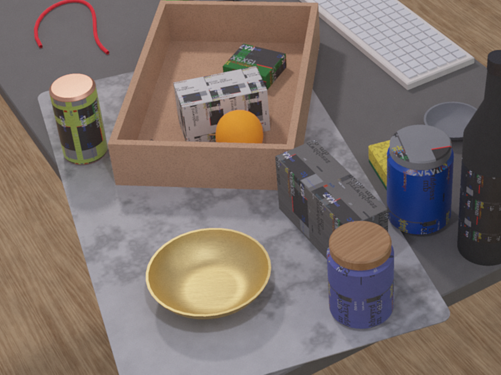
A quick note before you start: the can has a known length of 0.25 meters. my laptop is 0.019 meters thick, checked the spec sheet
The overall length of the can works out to 0.25 meters.
